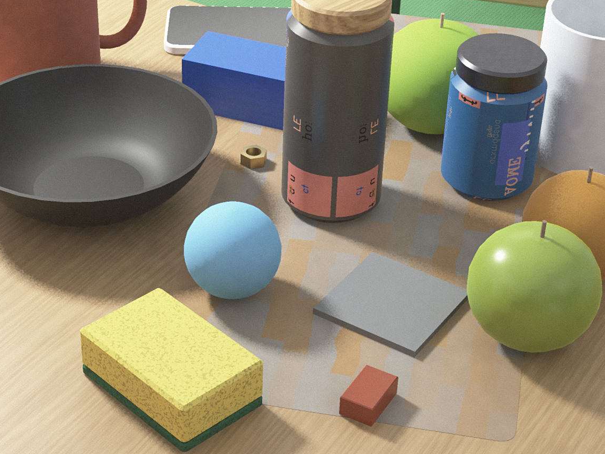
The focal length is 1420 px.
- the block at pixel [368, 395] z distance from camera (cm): 74.8
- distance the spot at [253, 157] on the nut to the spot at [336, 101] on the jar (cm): 11.8
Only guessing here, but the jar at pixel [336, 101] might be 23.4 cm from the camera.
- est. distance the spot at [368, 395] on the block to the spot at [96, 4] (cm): 39.5
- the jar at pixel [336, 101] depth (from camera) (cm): 84.1
